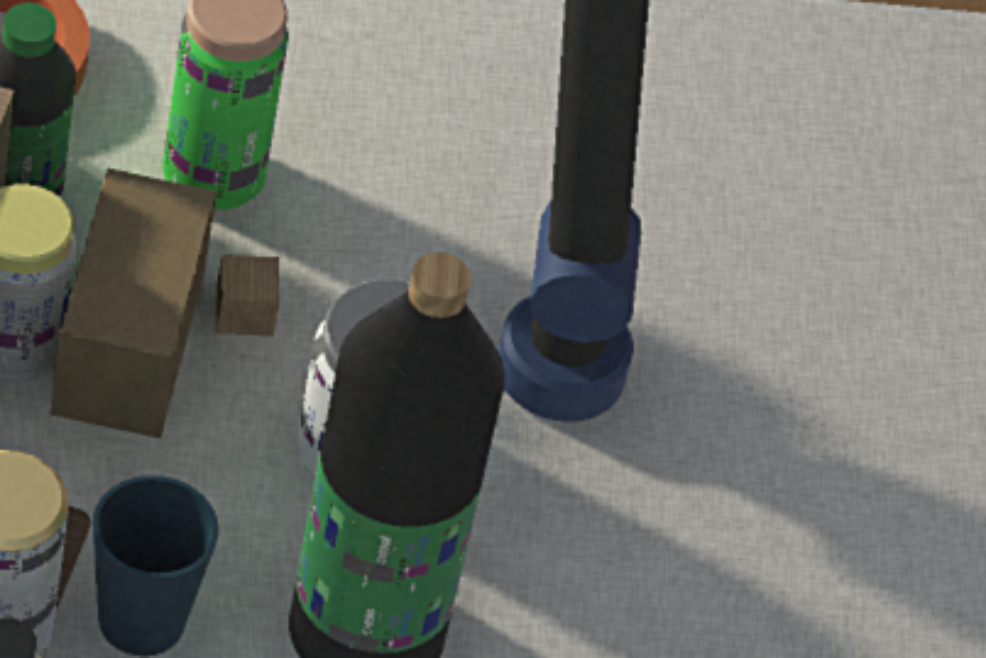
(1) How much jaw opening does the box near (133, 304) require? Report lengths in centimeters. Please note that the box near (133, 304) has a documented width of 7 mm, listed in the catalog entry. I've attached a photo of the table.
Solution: It looks closer to 7 centimetres, so I'd double-check that 7 mm.
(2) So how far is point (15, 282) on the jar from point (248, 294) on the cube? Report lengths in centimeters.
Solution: 16 centimetres.
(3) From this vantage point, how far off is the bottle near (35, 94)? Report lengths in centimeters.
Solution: 278 centimetres.
